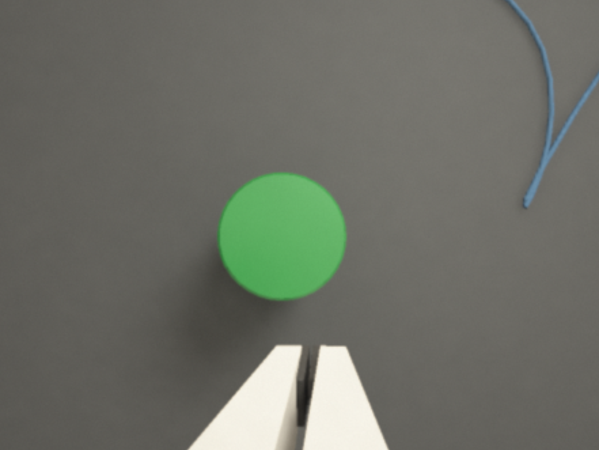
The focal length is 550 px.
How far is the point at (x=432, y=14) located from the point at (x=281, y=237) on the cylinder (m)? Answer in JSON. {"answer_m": 0.175}
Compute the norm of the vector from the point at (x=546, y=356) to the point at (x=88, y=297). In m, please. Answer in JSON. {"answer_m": 0.231}
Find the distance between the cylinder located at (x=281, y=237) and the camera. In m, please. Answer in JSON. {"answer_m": 0.199}
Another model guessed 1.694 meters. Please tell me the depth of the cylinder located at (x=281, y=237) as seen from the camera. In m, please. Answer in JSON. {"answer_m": 0.199}
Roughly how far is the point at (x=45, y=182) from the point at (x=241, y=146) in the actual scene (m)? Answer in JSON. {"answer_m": 0.092}
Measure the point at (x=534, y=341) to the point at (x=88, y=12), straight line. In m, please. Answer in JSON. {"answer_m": 0.281}
